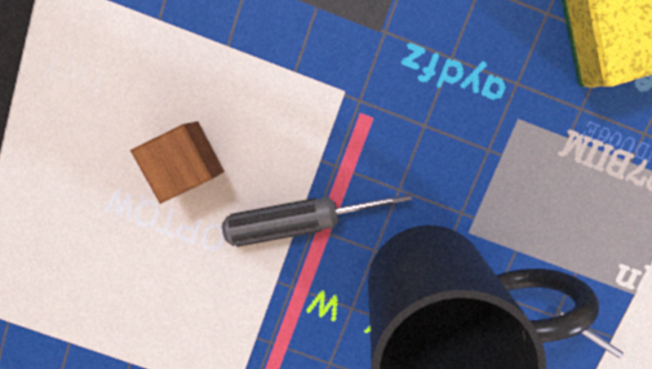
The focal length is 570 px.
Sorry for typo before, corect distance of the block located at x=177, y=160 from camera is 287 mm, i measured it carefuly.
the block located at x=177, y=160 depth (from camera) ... 287 mm
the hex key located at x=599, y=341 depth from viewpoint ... 316 mm
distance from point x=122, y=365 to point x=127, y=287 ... 50 mm
